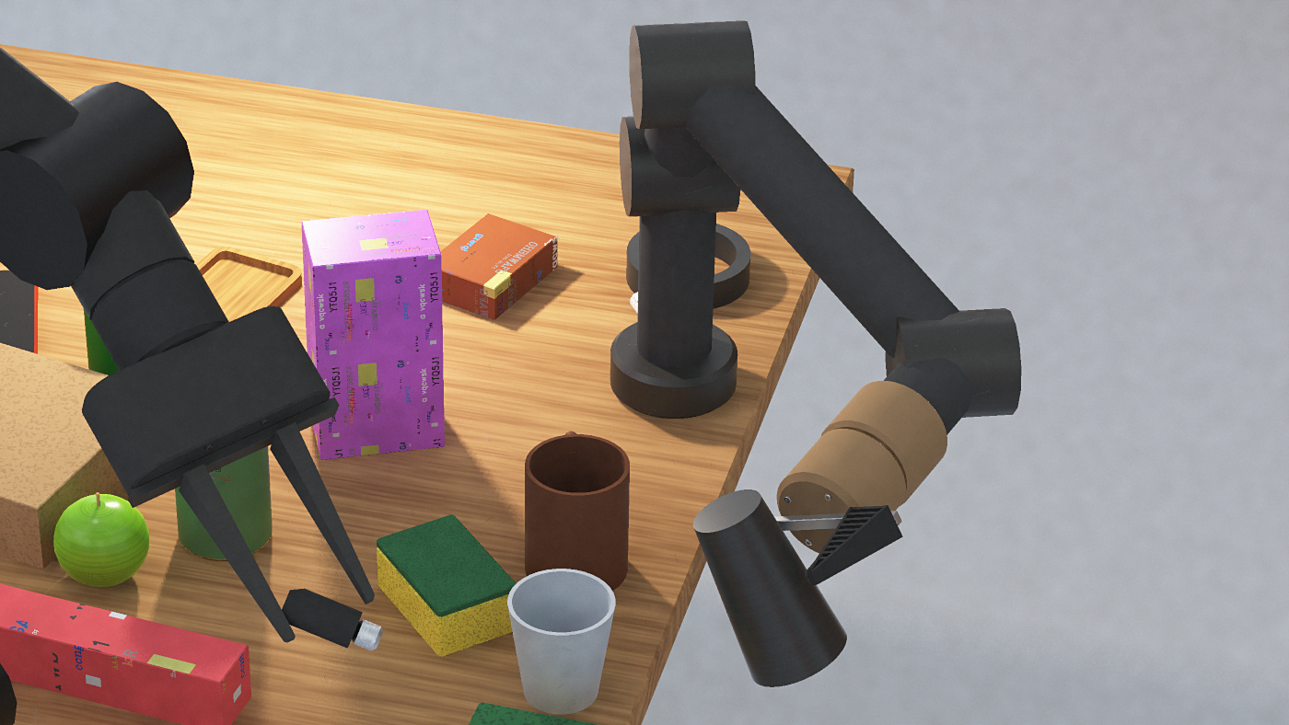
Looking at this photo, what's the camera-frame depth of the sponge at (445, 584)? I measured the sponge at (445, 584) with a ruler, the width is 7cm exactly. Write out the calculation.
Physical size = 7.0 cm (from the question)
Edges: (406, 618), (486, 550)
Size in pixels = √((486 − 406)² + (618 − 550)²) = 105 px
Focal length ≈ 3440 px
Distance from the camera = focal length × physical size ÷ size in pixels = 3440 × 7.0 ÷ 105 = 229.3 cm
